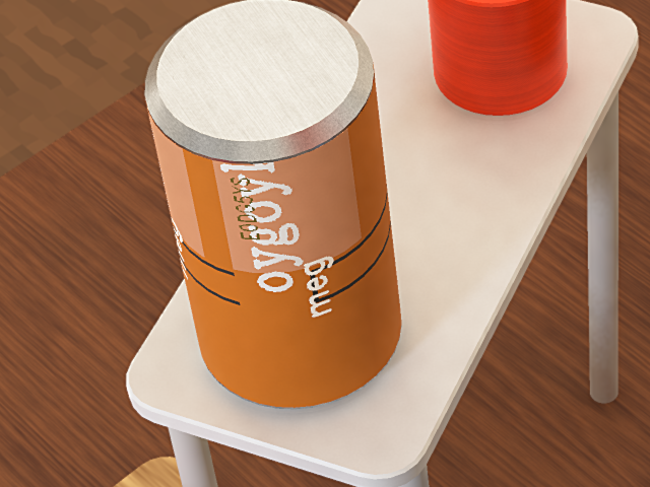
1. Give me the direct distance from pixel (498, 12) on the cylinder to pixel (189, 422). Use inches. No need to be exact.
The distance is about 7 inches.
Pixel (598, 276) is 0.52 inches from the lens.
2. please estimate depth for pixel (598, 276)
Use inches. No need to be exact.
0.52 inches can't be right. It looks like about 36 inches.
